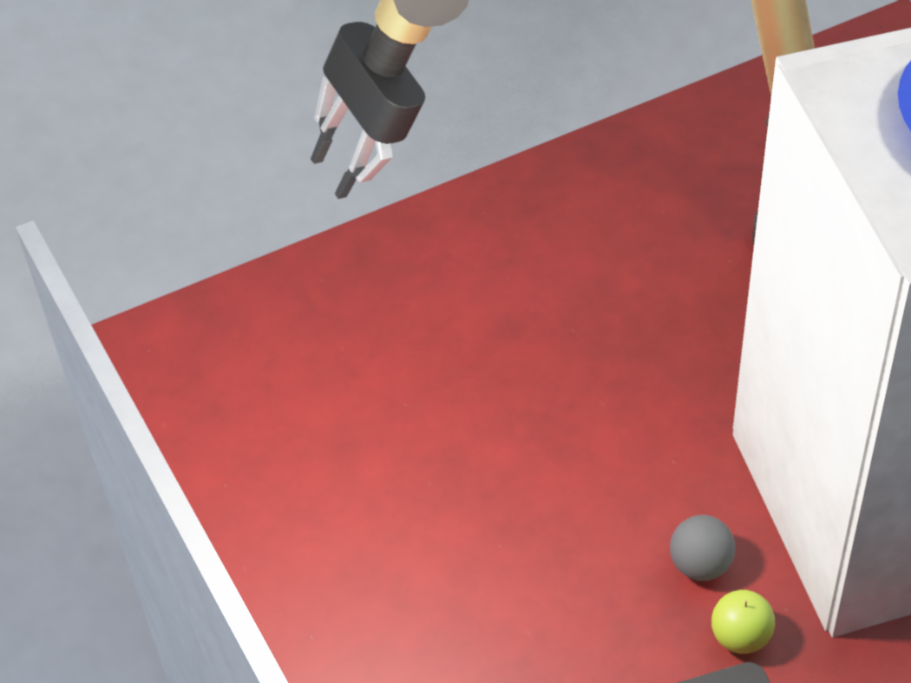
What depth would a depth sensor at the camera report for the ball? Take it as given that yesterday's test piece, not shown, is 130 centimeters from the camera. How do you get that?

Real size ≈ 6.5 cm
Opposite edges: (670, 547), (734, 547)
Size in the image = 734 − 670 = 64 px
Focal length ≈ 1830 px
Depth = focal length × real size ÷ size in the image = 1830 × 6.5 ÷ 64 = 185.9 cm
